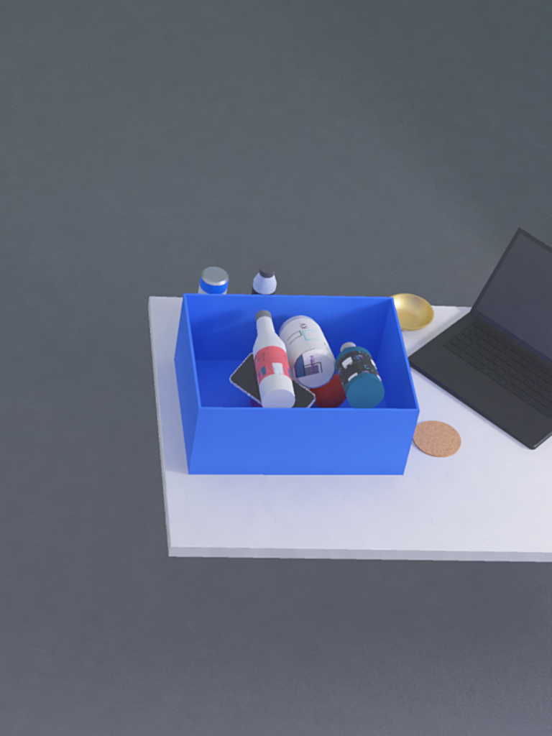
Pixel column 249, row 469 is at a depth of 3.97 metres.
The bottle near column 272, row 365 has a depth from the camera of 3.94 metres.
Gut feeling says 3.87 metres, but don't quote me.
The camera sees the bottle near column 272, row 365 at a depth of 3.94 metres.
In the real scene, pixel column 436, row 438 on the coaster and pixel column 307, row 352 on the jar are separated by 0.32 metres, point to point.
